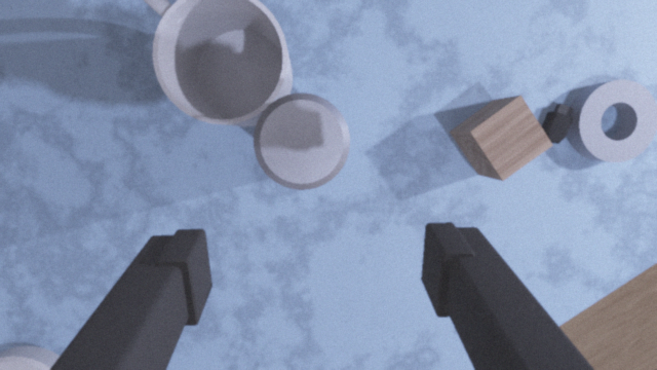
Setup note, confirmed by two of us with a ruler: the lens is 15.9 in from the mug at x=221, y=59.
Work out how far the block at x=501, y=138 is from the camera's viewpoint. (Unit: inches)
around 14.9 in
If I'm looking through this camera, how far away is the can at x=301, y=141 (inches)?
around 10.5 in
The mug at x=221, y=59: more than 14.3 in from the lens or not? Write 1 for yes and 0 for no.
1
